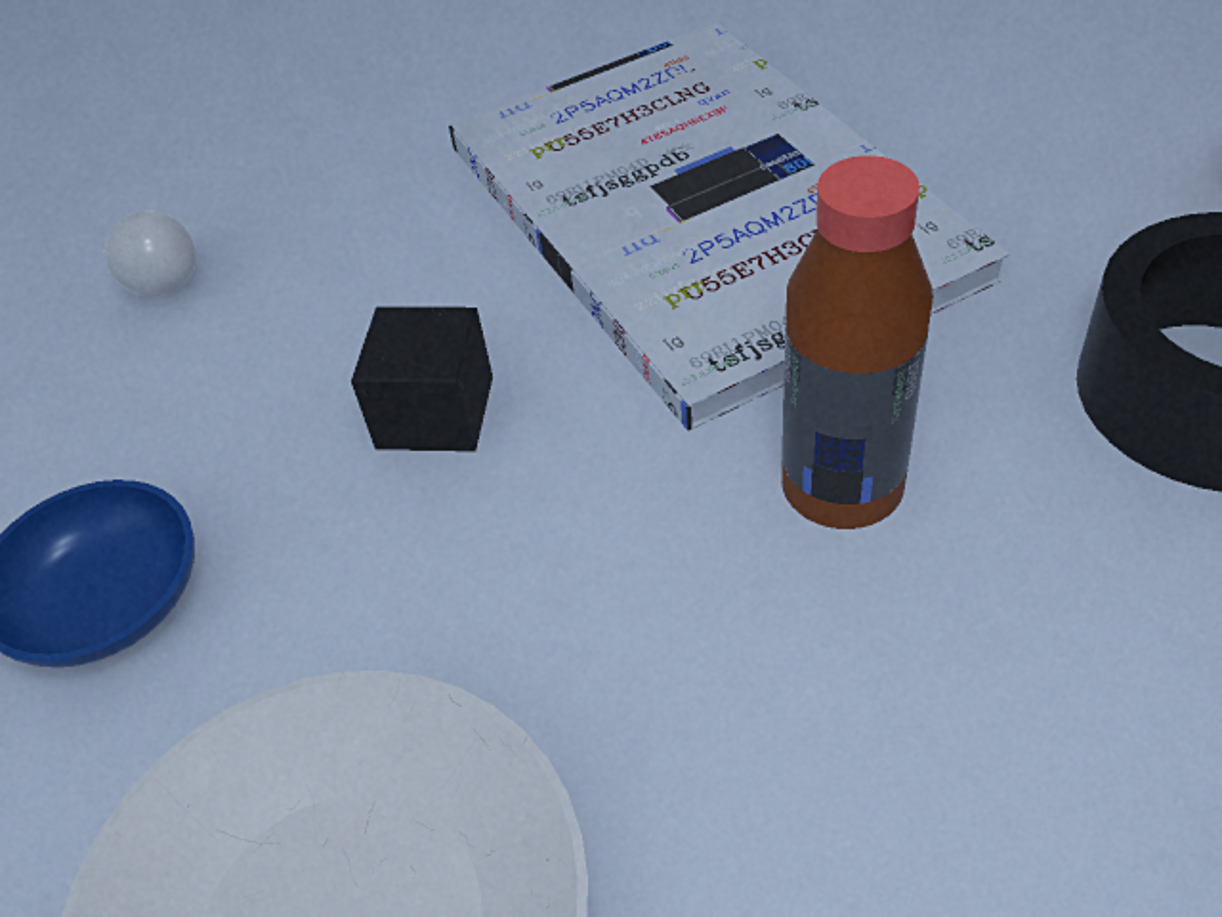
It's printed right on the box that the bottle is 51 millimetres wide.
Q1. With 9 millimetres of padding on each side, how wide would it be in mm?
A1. That would be 69 millimetres.

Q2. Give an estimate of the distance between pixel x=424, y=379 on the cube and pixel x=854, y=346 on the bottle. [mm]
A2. Straight line: 194 millimetres.

